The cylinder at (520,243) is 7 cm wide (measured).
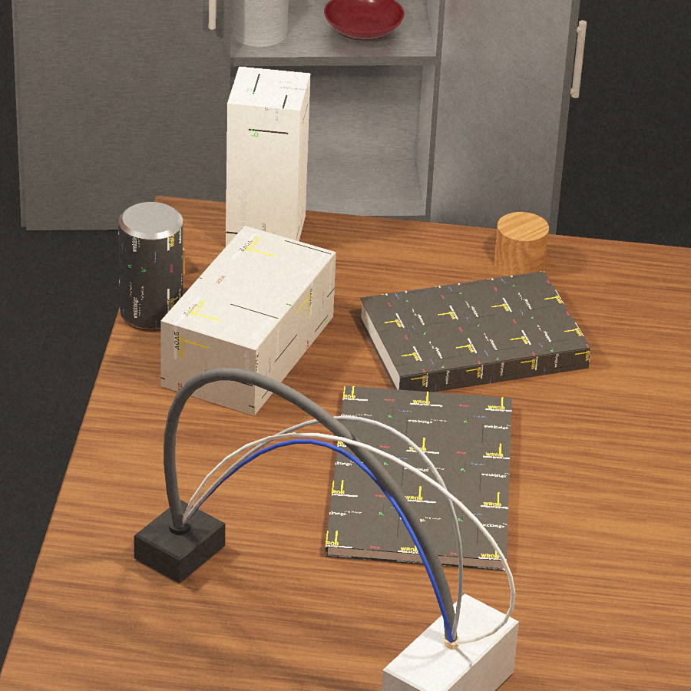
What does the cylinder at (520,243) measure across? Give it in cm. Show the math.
True span = 7.0 cm, as given
There's nothing to calculate: the width is 7.0 cm.
